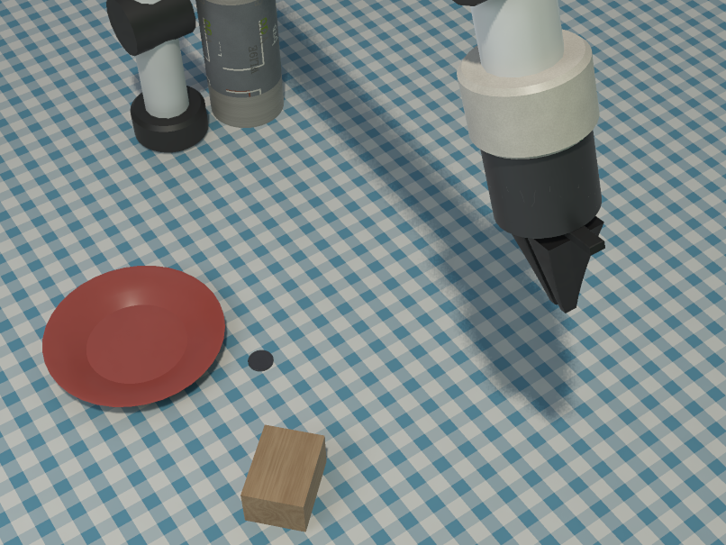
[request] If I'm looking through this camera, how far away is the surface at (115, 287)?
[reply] The distance between the lens and the surface at (115, 287) is 101.2 centimetres.
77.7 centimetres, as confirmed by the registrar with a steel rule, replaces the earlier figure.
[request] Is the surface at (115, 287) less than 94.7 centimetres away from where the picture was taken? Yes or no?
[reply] Yes.
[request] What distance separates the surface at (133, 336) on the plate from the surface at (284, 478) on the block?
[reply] Between the surface at (133, 336) on the plate and the surface at (284, 478) on the block, the distance is 16.6 centimetres.
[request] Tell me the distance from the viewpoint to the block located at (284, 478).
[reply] The block located at (284, 478) has a depth from the camera of 65.5 centimetres.
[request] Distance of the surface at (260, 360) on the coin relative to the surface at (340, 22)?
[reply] The vector from the surface at (260, 360) on the coin to the surface at (340, 22) has a length of 37.1 centimetres.
